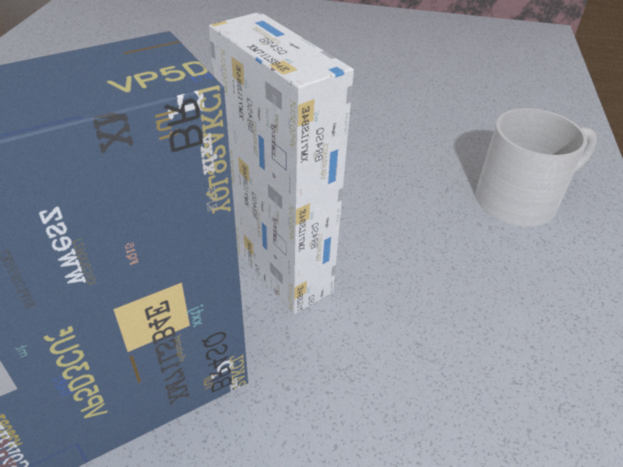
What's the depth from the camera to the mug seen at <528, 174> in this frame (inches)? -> ~18.4 inches
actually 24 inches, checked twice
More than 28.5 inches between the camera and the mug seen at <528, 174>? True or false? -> false
